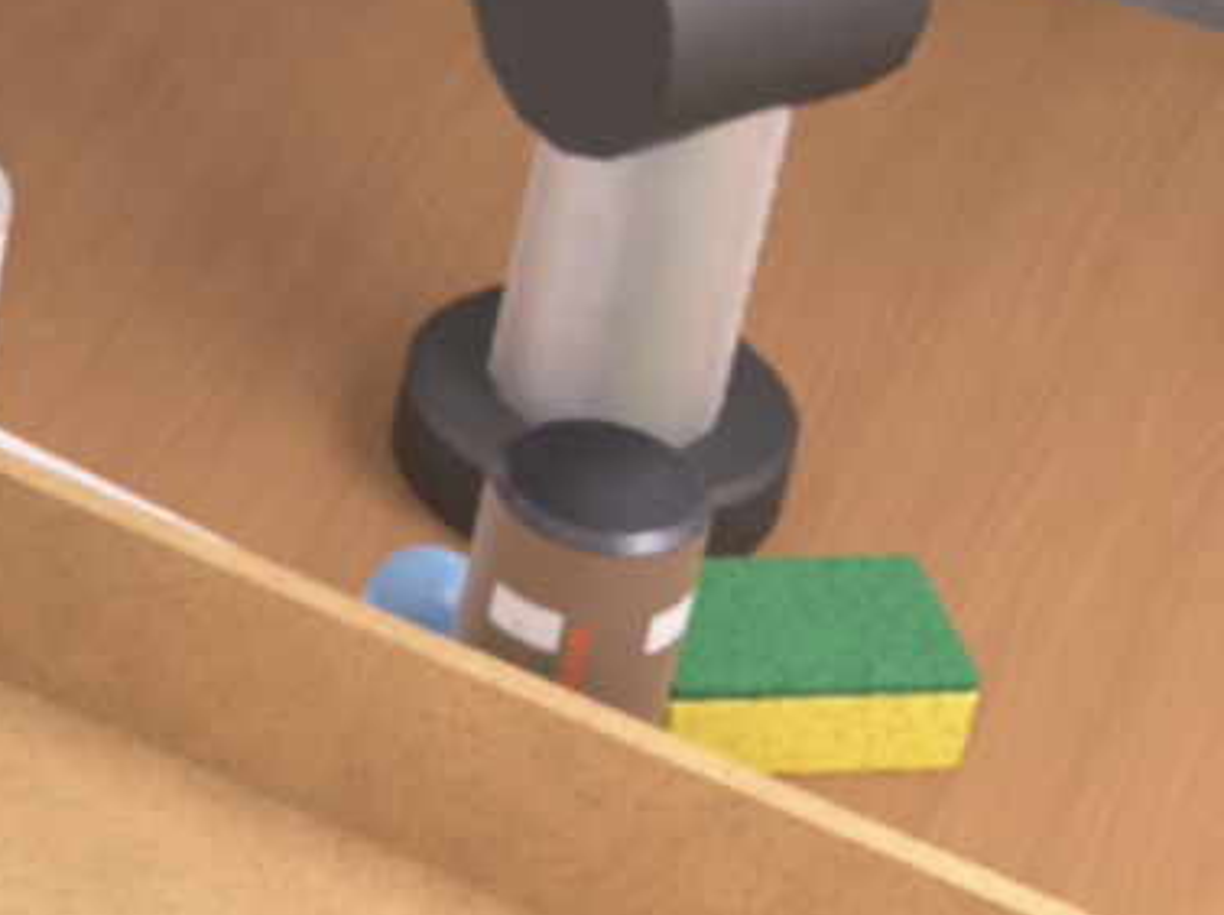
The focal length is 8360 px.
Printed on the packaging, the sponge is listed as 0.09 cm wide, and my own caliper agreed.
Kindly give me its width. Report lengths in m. About 0.09 meters, going by the photo. Is 0.09 cm a typo?
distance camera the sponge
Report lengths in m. 2.52 meters
